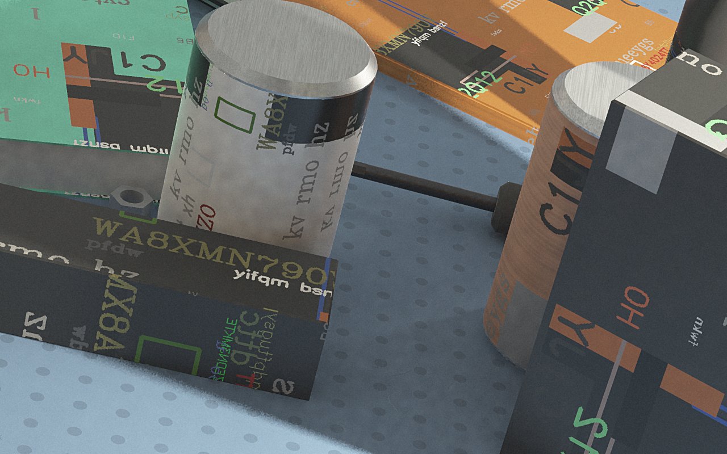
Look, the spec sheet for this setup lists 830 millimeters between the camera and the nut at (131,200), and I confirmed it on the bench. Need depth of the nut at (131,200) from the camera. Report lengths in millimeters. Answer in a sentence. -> The camera is separated from the nut at (131,200) by 830 millimeters.
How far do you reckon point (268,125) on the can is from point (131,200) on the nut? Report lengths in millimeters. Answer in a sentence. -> The 3D distance between point (268,125) on the can and point (131,200) on the nut comes to 94 millimeters.
